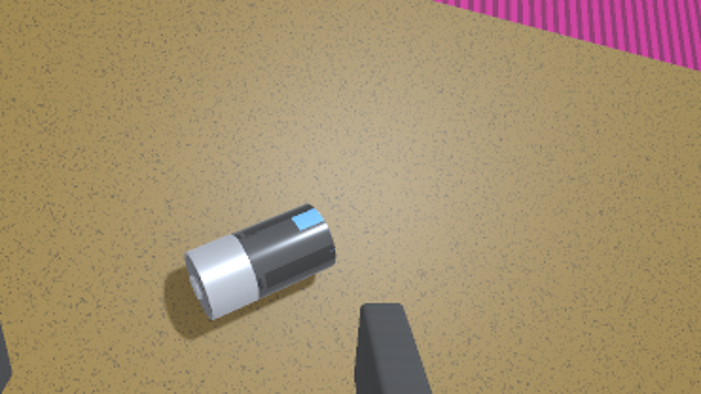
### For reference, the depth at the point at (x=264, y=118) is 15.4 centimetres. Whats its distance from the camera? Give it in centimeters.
15.4

